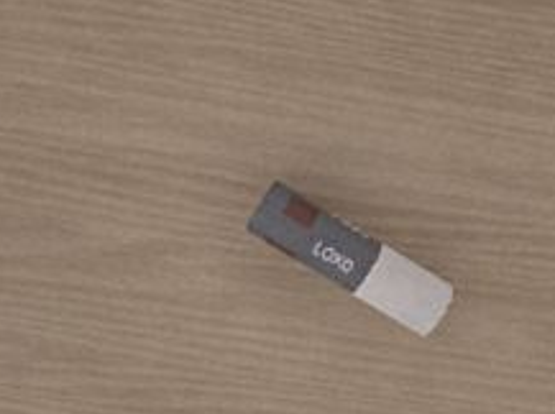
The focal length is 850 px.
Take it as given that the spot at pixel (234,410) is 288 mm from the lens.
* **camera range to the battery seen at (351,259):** 254 mm
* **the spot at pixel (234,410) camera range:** 288 mm
